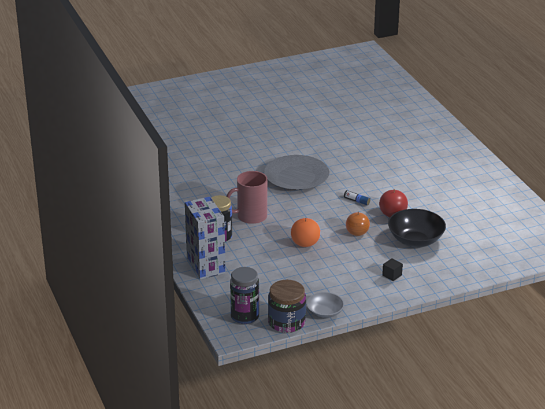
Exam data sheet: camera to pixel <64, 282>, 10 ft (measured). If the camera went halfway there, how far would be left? 5 ft
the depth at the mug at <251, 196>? 8.5 ft
